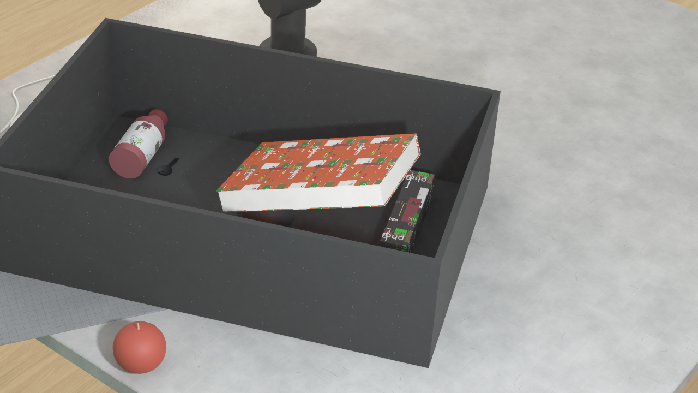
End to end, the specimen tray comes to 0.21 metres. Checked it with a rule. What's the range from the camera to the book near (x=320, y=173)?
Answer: about 1.74 metres
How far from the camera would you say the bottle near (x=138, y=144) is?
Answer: about 1.94 metres
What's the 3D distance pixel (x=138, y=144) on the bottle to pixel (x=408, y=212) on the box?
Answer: about 0.41 metres
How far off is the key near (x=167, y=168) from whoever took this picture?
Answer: about 1.97 metres
